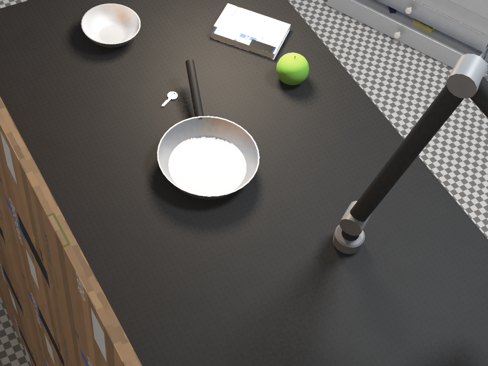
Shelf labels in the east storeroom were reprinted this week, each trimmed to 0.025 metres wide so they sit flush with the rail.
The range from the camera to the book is 2.28 metres.
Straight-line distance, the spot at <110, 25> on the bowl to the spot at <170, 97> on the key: 0.3 metres.
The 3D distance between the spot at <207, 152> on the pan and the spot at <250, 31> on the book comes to 0.42 metres.
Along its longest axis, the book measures 0.19 metres.
